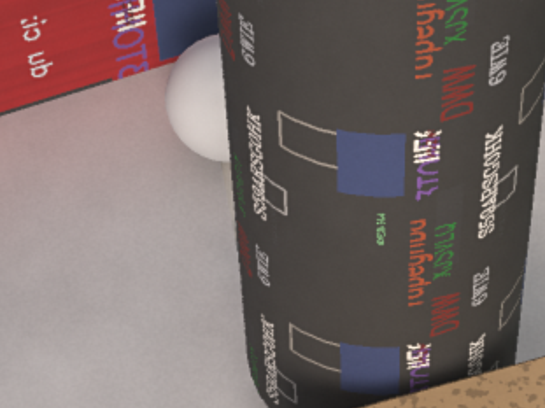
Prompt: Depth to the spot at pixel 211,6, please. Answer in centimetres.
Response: 39.7 cm.

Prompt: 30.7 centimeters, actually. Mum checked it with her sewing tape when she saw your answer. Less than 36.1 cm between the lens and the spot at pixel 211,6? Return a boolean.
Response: True

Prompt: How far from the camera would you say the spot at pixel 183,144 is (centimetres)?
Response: 30.2 cm.

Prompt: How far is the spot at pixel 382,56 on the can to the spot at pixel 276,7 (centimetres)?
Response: 1.3 cm.

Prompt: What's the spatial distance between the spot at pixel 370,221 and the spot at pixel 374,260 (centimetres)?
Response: 0.8 cm.

